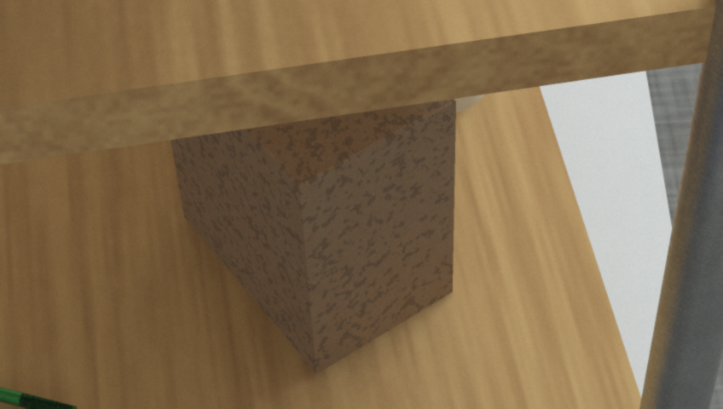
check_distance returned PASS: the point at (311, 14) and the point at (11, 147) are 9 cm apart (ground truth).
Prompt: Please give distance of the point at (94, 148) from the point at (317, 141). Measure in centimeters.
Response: 15

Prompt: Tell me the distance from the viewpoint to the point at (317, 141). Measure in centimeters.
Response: 60

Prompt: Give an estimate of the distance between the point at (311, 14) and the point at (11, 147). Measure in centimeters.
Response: 9

